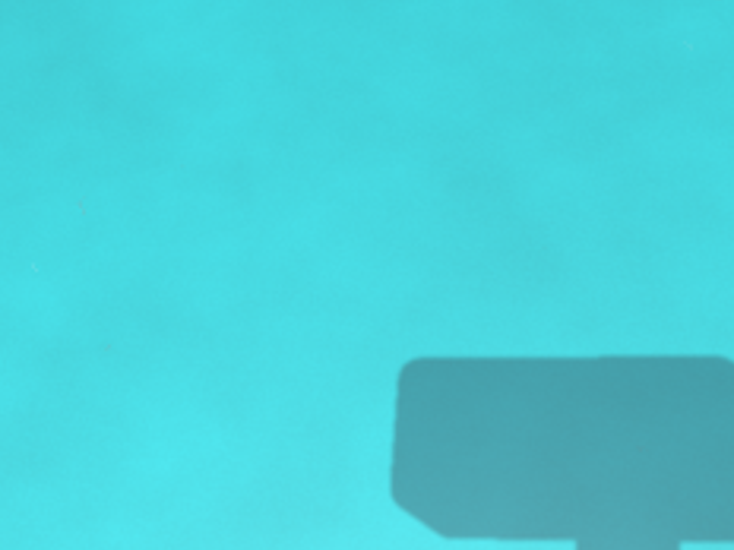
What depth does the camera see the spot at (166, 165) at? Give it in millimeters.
285 millimetres.
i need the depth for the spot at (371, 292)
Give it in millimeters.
266 millimetres.
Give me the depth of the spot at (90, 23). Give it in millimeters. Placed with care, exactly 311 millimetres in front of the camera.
311 millimetres.
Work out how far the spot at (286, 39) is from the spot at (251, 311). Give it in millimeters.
76 millimetres.
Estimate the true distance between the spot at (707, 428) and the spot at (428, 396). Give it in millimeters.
48 millimetres.
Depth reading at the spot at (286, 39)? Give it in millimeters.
307 millimetres.
